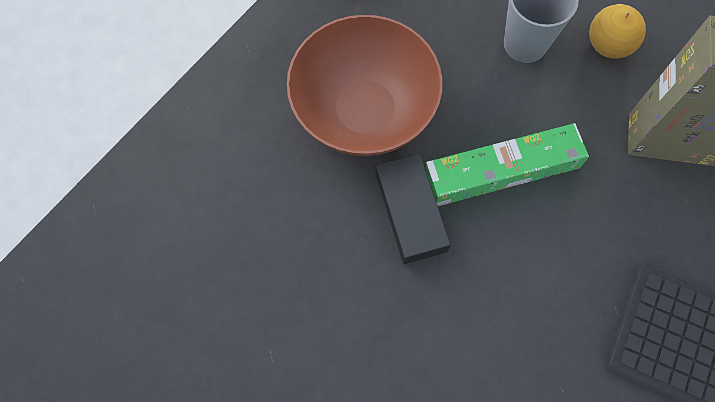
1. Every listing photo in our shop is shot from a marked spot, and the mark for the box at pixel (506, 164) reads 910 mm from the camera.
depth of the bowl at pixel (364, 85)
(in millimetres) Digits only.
996
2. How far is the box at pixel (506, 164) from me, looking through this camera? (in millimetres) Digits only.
910
